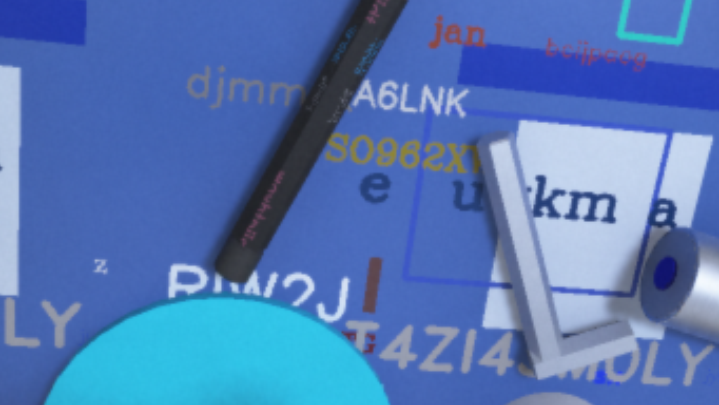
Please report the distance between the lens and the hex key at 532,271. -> Approx. 25 centimeters
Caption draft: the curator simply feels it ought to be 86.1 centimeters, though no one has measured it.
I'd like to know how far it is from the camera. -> Approx. 25 centimeters
